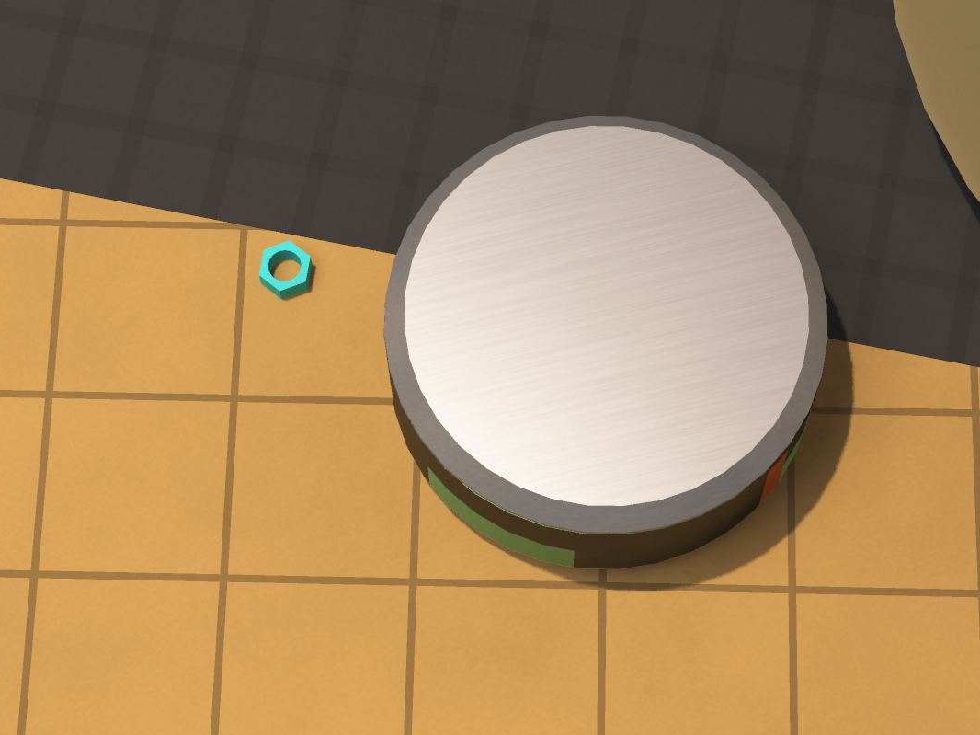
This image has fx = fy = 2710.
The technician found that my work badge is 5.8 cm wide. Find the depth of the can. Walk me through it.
Actual size ≈ 8.4 cm
Opposite edges: (385, 342), (826, 342)
Apparent size = 826 - 385 = 441 px
Distance from the camera = focal length · actual size / apparent size = 2710 · 8.4 / 441 = 51.6 cm
